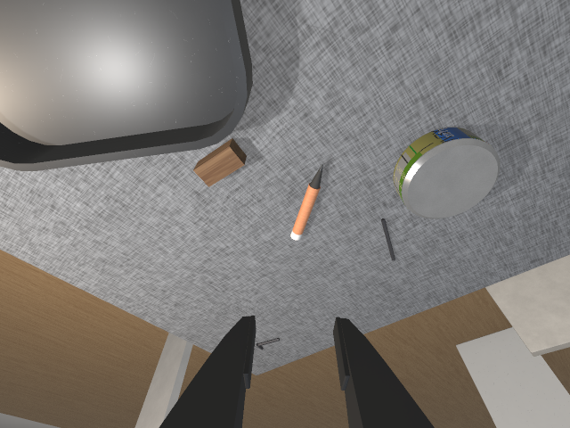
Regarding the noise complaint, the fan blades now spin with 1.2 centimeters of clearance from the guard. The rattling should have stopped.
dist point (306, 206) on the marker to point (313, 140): 7 centimeters.
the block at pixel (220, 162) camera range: 25.6 centimeters.
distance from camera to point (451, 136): 23.5 centimeters.
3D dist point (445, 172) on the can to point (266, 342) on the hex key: 39.7 centimeters.
